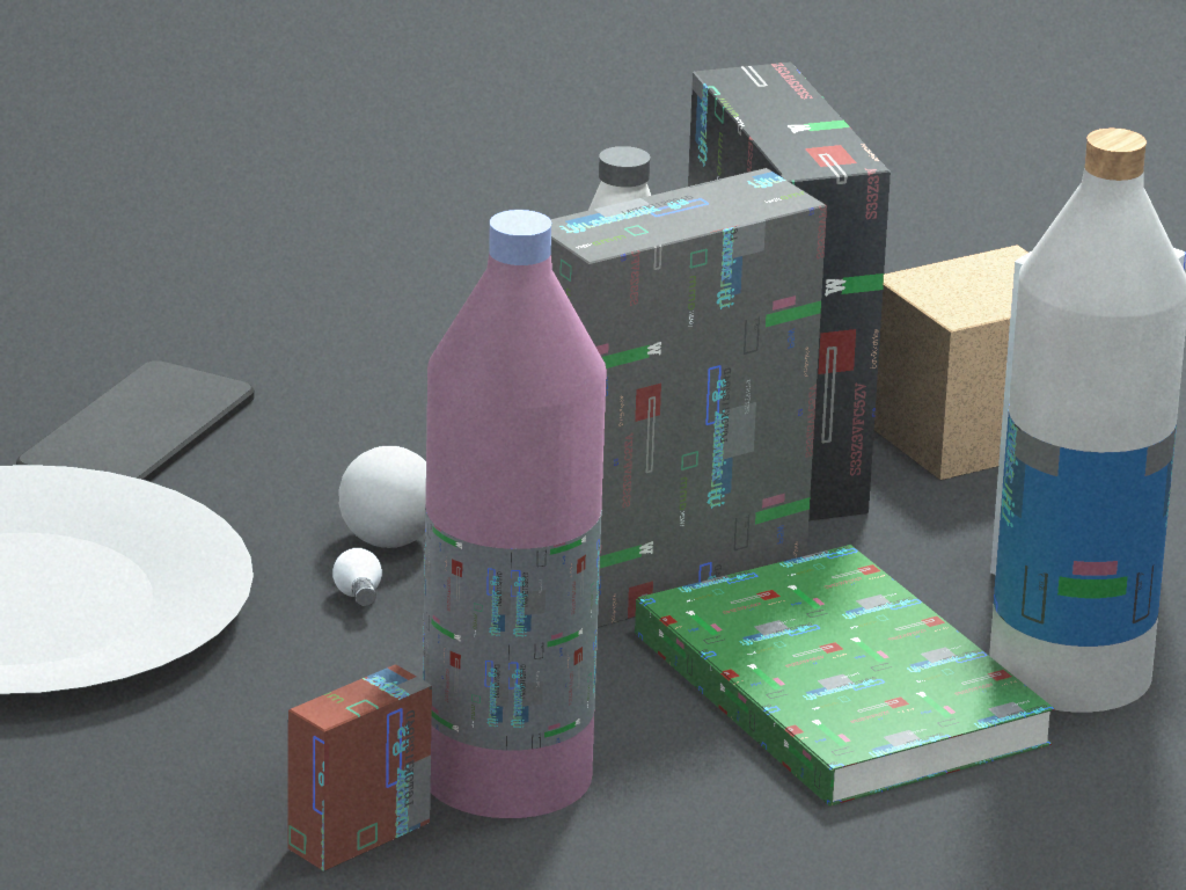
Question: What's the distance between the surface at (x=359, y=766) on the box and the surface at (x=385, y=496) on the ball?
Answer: Straight line: 1 foot.

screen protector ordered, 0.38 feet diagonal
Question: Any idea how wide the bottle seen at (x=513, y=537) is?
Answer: roughly 0.3 feet

